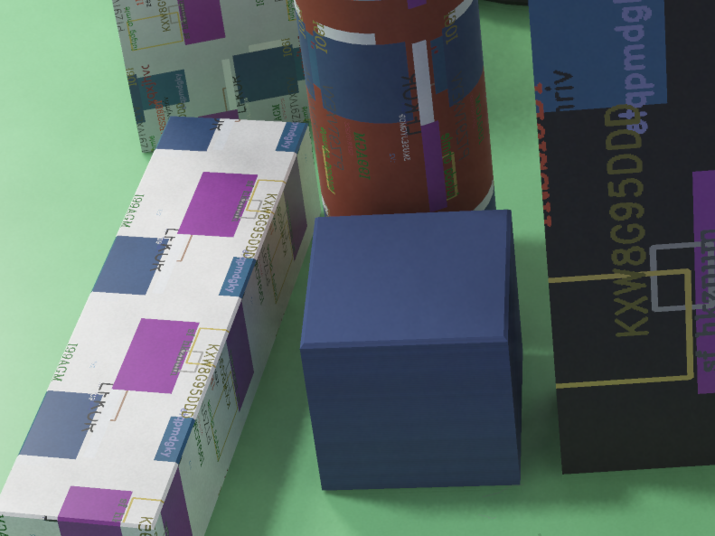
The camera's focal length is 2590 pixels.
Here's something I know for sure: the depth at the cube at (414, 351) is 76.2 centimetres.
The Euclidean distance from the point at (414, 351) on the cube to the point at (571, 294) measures 5 centimetres.
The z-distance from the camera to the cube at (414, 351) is 76.2 centimetres.
